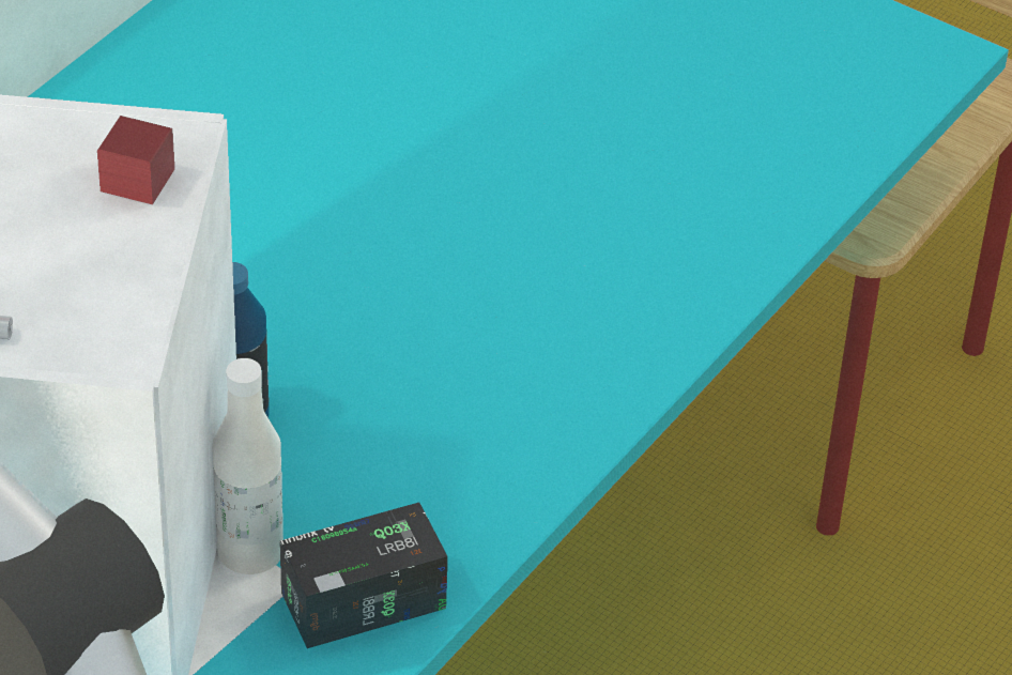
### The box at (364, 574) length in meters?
0.15 m.

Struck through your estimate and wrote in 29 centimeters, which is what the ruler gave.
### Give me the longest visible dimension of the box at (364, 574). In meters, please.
0.29 m.

